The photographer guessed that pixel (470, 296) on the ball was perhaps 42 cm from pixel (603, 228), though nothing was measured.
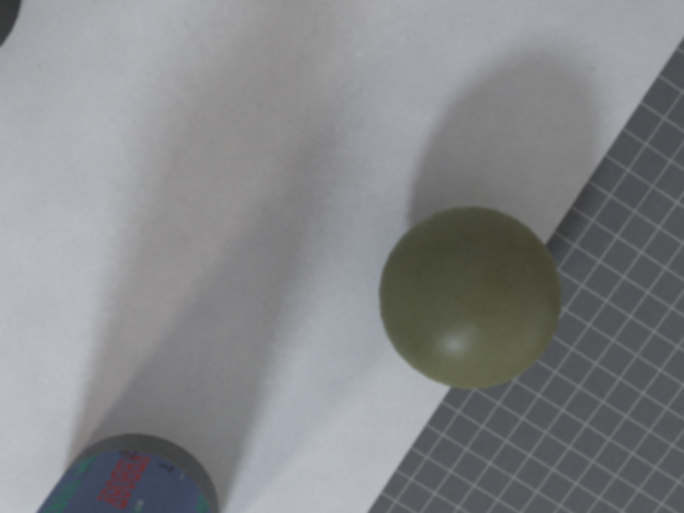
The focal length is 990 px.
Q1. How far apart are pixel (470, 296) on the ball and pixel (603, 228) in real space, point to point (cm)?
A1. My estimate is 7.6 cm.

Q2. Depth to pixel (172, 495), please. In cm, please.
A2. About 31.9 cm from the camera.

